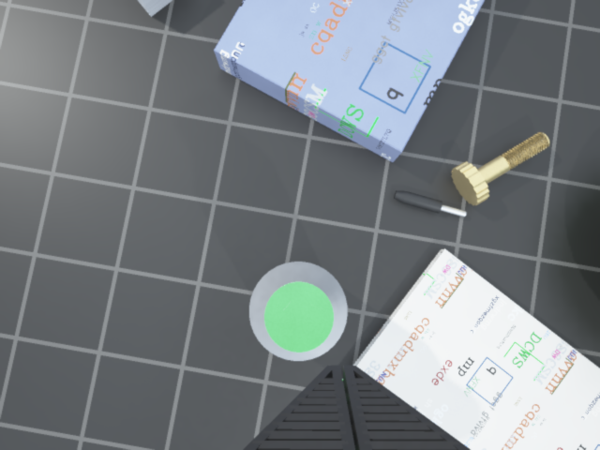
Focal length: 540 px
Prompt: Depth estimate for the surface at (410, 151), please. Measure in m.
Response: 0.373m

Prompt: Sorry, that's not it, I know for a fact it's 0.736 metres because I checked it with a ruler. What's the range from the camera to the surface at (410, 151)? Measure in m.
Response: 0.736m

